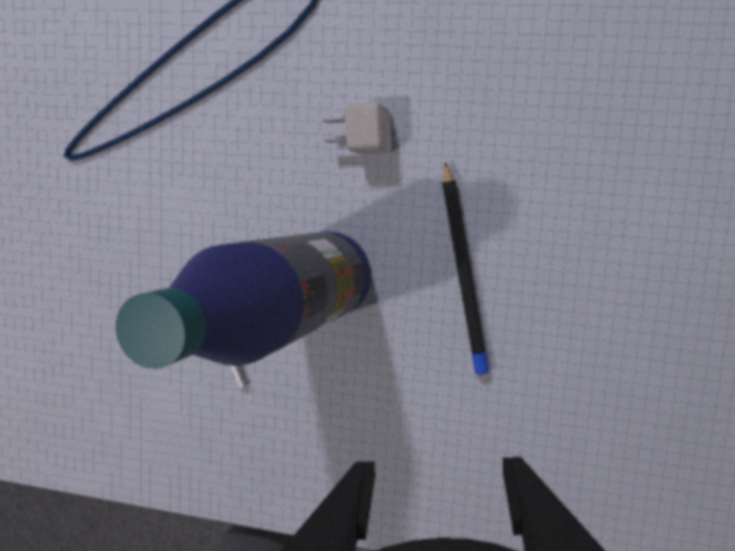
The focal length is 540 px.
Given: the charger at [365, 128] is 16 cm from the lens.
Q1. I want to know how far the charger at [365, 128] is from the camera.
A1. 16 cm from the camera.

